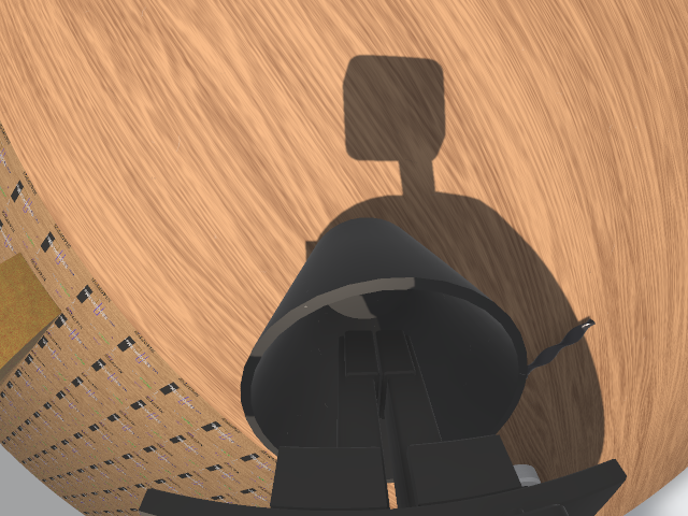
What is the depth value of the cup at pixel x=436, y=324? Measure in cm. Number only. 15
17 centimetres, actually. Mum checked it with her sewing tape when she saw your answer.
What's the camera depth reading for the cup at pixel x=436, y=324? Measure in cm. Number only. 17
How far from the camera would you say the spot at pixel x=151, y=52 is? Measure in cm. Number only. 15
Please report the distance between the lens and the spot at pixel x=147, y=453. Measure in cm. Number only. 189
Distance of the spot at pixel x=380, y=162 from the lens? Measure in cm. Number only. 18
